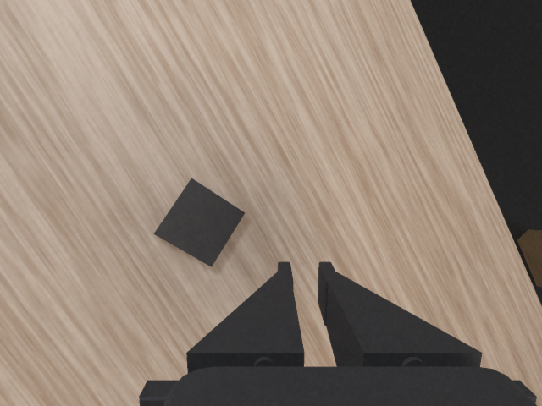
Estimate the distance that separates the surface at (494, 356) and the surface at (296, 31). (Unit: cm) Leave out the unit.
42.4
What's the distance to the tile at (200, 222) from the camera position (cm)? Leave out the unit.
24.5
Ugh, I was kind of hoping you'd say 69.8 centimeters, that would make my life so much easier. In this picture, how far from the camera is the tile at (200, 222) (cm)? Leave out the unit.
24.5
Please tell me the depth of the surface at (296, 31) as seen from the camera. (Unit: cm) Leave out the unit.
28.4
